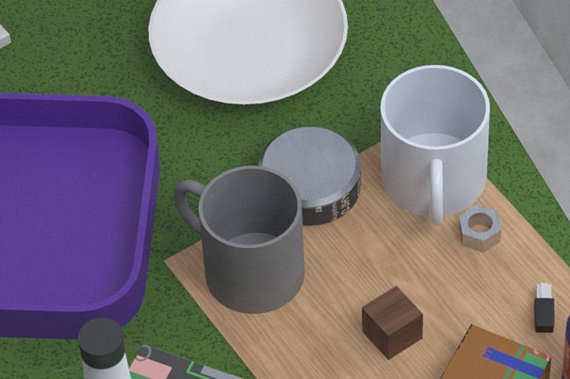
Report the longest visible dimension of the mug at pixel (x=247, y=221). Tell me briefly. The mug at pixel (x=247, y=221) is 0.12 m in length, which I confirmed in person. Based on your figure, 0.12 m.
